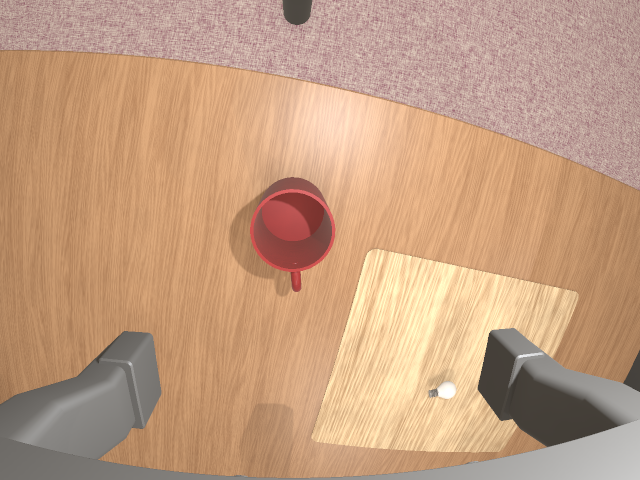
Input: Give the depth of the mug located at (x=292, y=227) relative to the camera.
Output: 46.9 cm
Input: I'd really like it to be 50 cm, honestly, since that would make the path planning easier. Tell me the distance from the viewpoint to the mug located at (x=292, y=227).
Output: 46.9 cm
